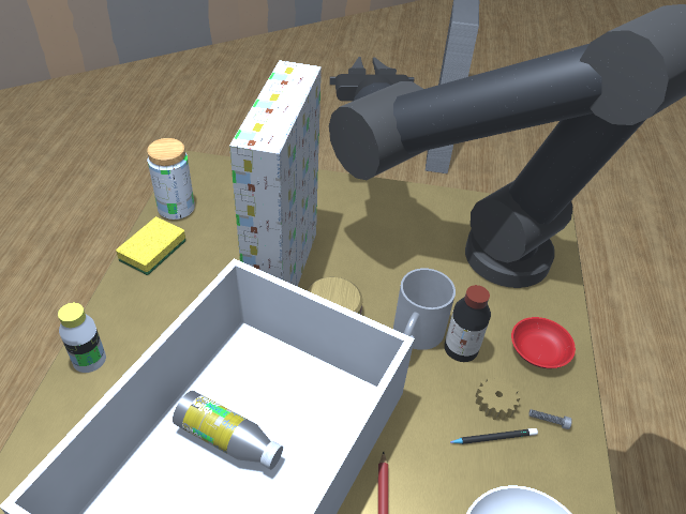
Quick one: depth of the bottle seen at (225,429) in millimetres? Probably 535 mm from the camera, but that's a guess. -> 740 mm
